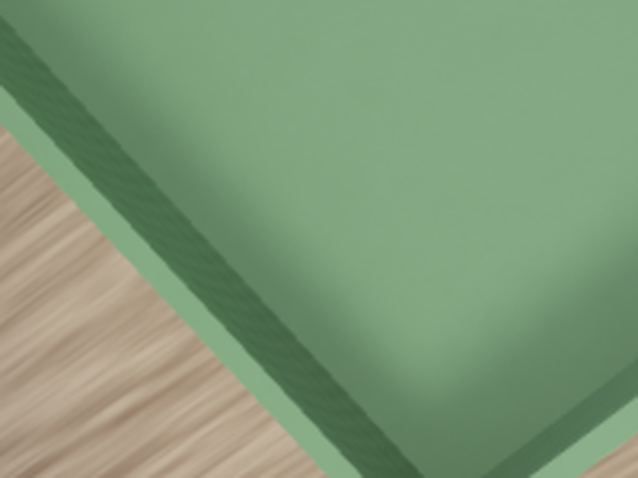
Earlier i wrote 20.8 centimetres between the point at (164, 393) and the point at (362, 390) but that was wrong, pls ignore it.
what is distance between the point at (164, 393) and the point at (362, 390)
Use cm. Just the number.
5
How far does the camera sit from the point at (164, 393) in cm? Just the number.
38.1
